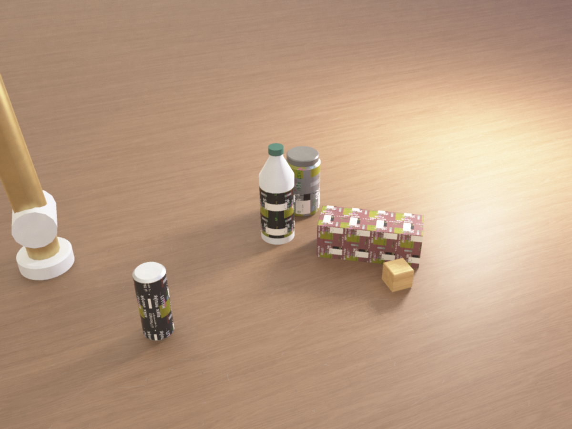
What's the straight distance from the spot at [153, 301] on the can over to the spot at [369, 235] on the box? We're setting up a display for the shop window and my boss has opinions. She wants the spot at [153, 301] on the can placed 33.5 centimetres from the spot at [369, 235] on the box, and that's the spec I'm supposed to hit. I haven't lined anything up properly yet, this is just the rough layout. 42.9 centimetres.
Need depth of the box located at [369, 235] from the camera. 120.2 centimetres.
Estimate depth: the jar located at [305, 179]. 131.4 centimetres.
